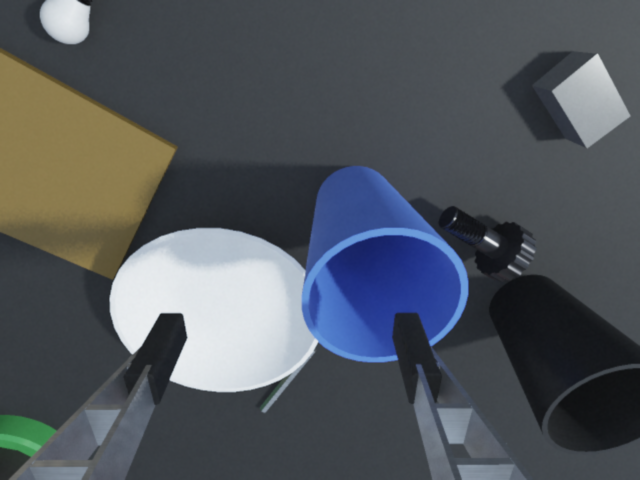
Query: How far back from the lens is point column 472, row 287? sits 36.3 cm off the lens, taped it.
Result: 36.3 cm.
